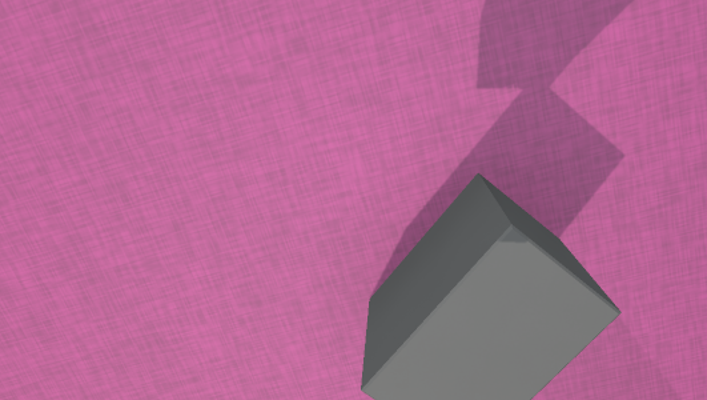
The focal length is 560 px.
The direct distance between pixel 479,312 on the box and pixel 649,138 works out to 10.8 centimeters.
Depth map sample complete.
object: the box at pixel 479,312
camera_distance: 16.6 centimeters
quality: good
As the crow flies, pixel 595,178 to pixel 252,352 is 16.8 centimeters.
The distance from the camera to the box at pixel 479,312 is 16.6 centimeters.
